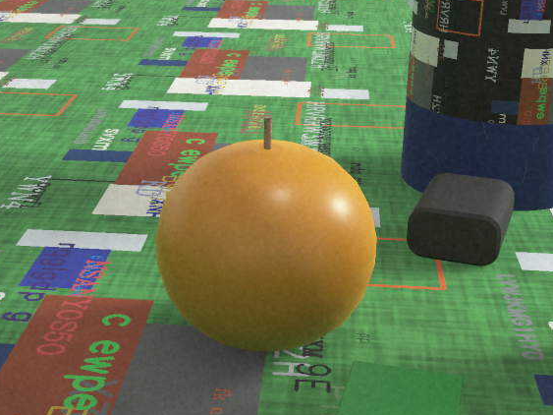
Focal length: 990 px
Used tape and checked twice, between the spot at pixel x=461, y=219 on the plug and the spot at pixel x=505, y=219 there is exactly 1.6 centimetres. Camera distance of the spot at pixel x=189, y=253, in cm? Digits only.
22.5
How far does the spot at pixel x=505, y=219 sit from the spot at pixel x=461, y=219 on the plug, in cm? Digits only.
1.6
